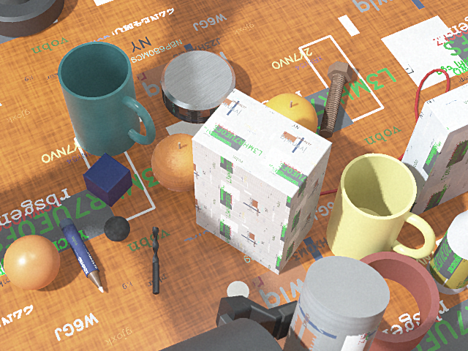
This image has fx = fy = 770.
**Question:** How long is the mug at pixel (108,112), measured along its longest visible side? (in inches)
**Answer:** 5

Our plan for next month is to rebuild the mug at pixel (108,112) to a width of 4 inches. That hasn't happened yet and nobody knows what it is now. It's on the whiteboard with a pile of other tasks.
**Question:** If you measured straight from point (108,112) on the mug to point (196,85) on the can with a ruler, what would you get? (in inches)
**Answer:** 4.8

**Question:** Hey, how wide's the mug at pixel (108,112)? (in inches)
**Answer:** 2.8

